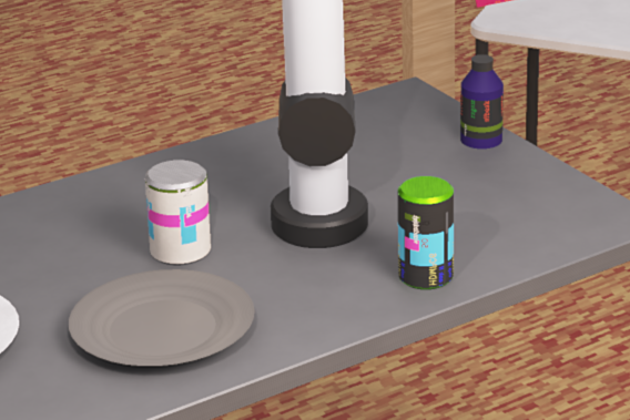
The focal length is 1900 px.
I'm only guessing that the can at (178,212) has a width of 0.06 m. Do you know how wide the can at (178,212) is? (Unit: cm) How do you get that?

Depth ≈ 229.6 cm
Edge pixels: (148, 214), (208, 211)
Apparent size = √((208 - 148)² + (214 - 211)²) = 60 px
True size = depth · apparent size / focal length = 229.6 · 60 / 1900 = 7.3 cm
